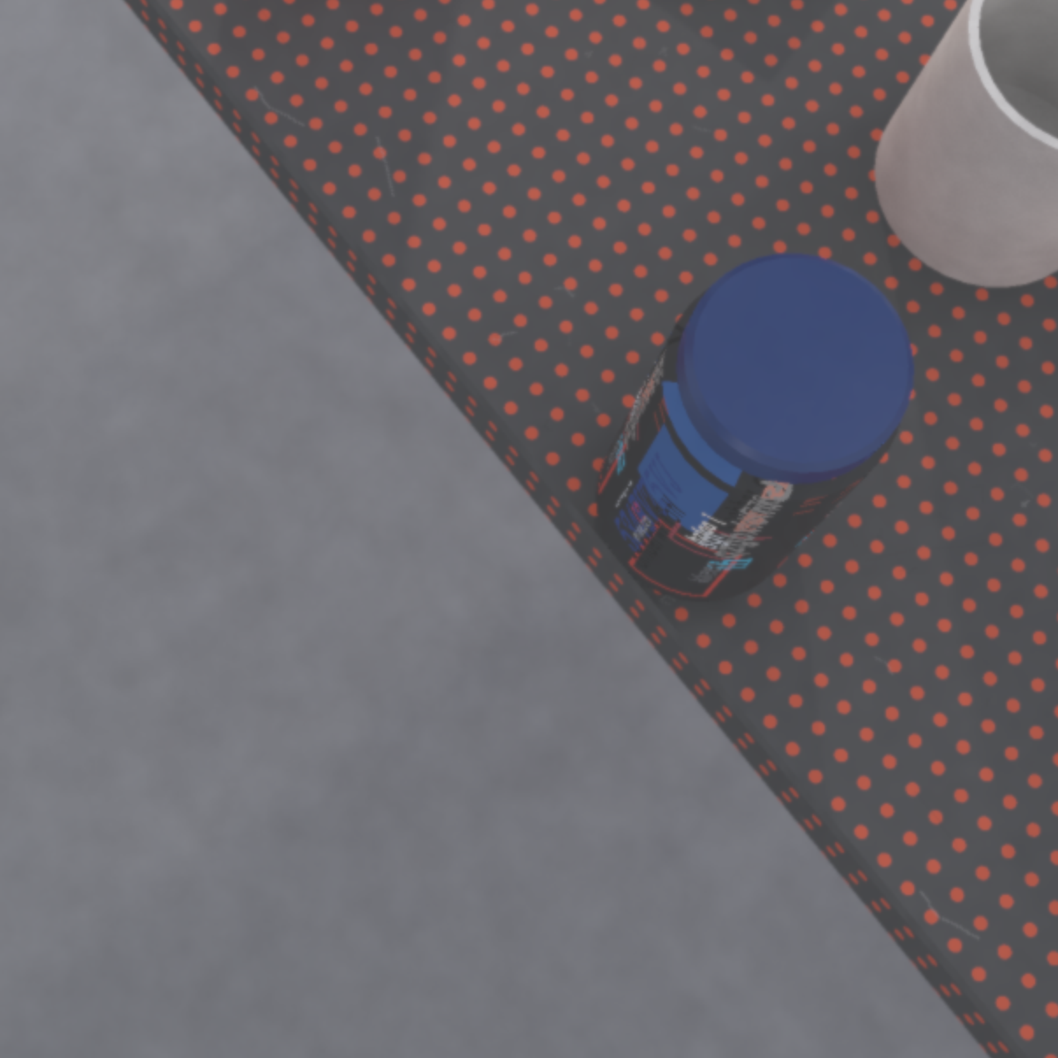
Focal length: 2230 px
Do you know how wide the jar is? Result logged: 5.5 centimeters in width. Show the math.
Actual span = 5.5 cm, as given
Answer: 5.5 cm
